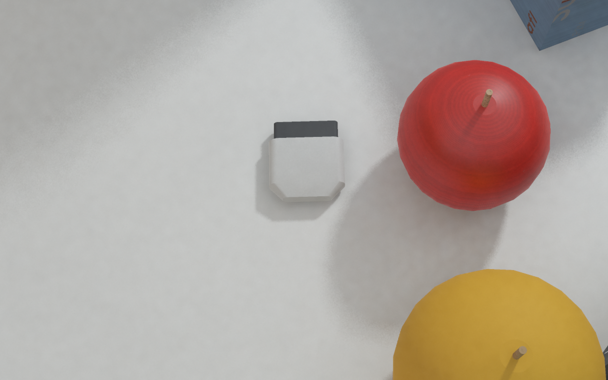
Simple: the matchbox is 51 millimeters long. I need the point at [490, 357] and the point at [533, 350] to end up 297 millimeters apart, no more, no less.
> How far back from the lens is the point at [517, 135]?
It's roughly 326 millimeters from the lens.
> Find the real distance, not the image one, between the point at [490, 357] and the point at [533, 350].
It comes to 14 millimeters.
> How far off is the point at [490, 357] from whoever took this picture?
Roughly 281 millimeters from the viewpoint.
